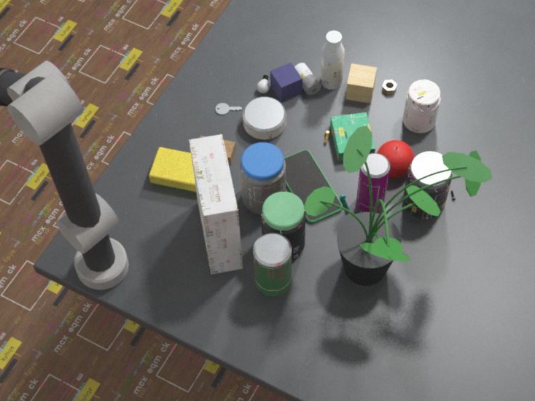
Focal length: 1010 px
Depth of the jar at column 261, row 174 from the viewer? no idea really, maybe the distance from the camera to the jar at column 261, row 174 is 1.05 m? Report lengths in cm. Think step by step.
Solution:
Actual size ≈ 8.0 cm
Edges: (240, 178), (285, 178)
Apparent size = 285 − 240 = 45 px
Depth = focal length × actual size ÷ apparent size = 1010 × 8.0 ÷ 45 = 179.6 cm
